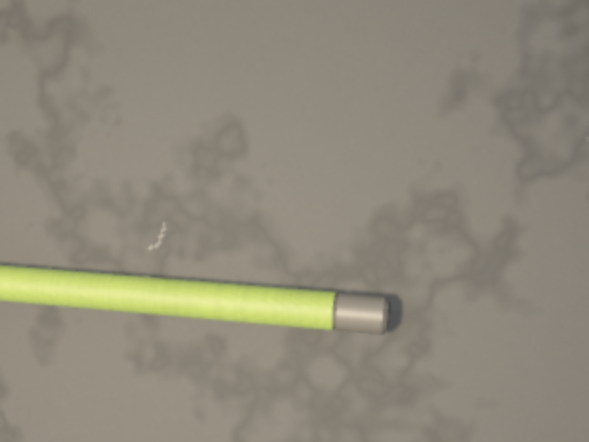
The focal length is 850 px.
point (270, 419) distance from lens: 20 cm
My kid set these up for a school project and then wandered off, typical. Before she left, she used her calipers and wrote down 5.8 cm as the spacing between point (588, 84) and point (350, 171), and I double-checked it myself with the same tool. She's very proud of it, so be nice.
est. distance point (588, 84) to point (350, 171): 5.8 cm
